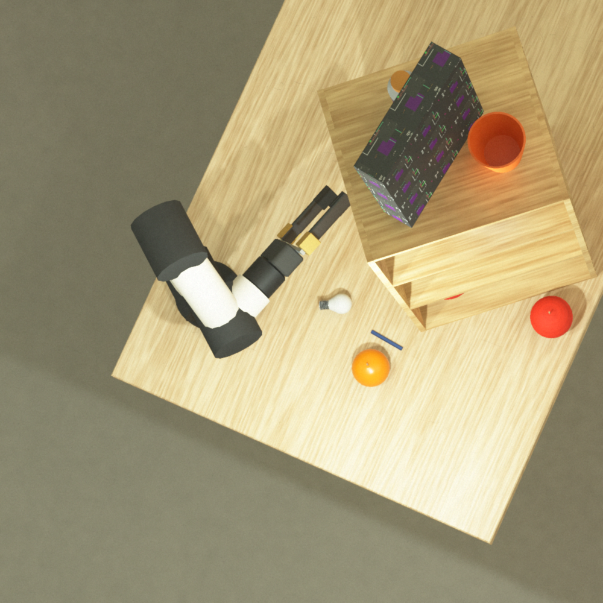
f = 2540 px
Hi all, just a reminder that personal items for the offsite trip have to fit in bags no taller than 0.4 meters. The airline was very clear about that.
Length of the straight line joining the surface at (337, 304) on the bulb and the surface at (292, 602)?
0.99 meters
